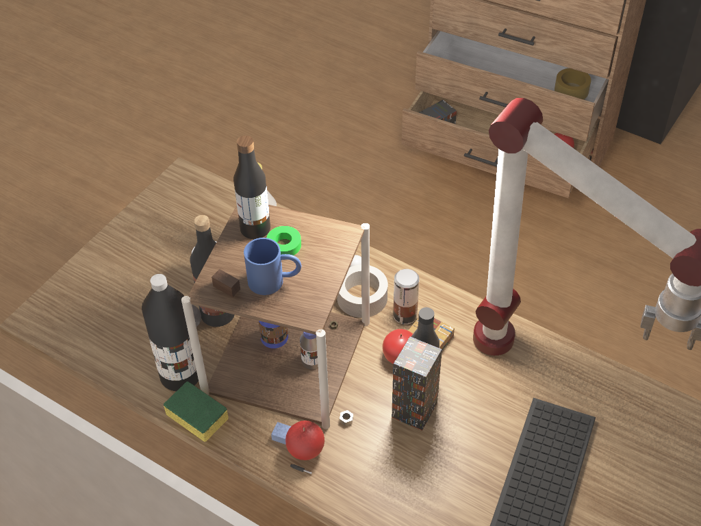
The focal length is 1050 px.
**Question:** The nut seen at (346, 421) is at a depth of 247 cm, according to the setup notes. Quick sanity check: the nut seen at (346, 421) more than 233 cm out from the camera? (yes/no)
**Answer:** Yes

